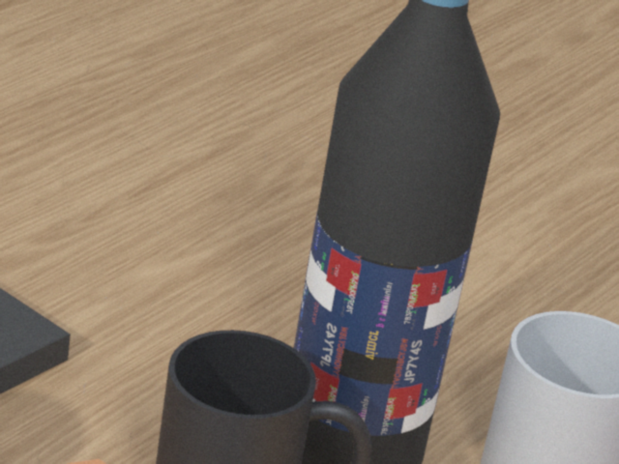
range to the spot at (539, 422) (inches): 41.9
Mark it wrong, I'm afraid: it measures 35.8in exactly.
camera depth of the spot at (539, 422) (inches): 35.8
